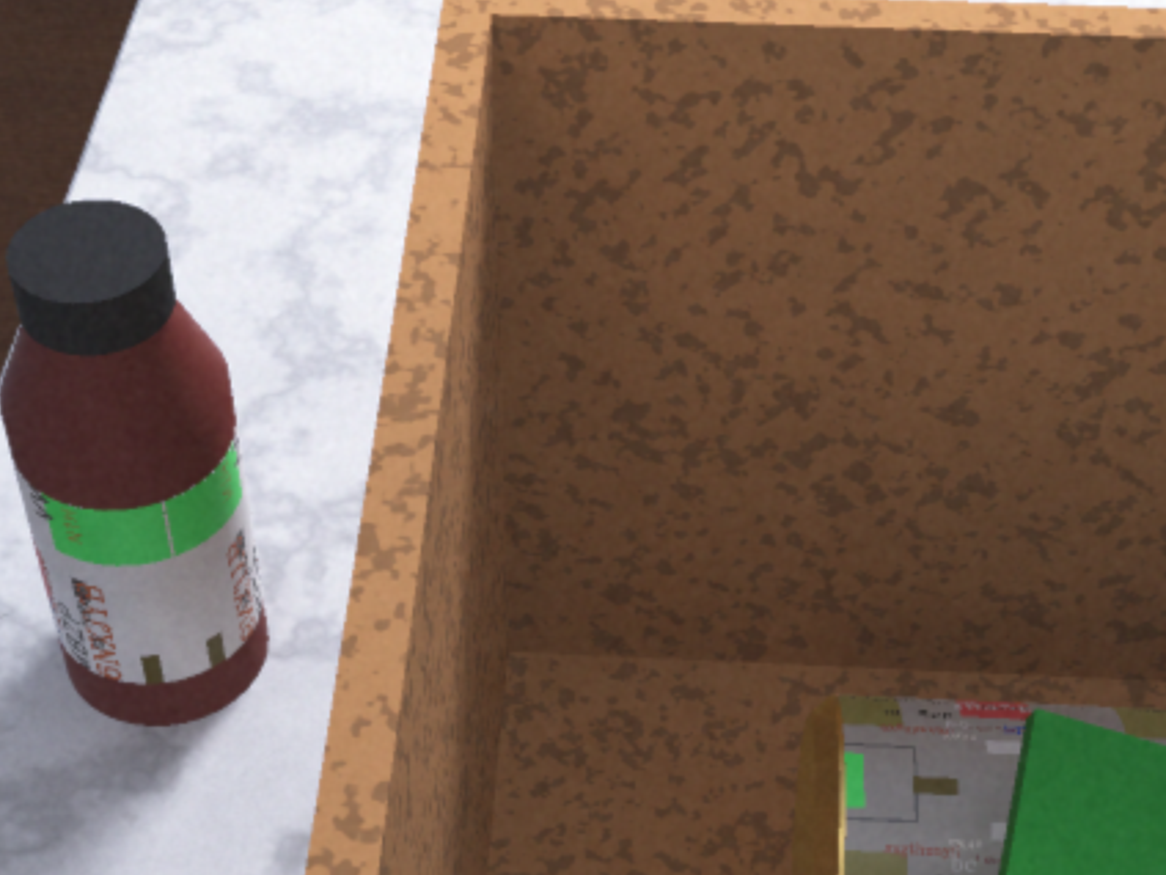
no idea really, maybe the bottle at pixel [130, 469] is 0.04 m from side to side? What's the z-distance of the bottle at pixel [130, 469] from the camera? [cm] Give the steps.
Real size ≈ 4.5 cm
Endpoints: (19, 489), (238, 434)
Apparent size = √((238 - 19)² + (489 - 434)²) = 226 px
Focal length ≈ 2280 px
Depth = focal length × real size / apparent size = 2280 × 4.5 / 226 = 45.4 cm
